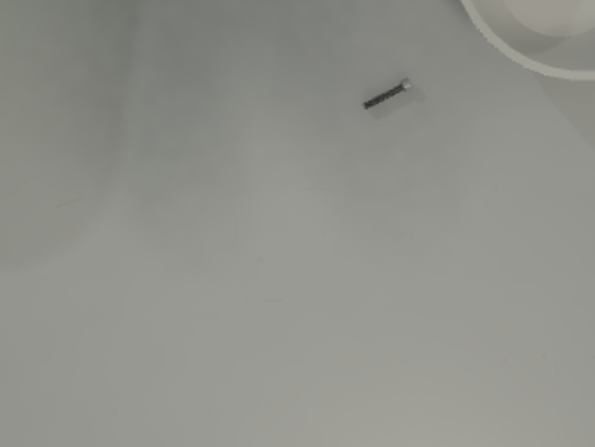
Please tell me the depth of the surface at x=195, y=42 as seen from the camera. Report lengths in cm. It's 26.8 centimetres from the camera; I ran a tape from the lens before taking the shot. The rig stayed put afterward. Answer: 26.8
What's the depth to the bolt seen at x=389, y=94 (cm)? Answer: 26
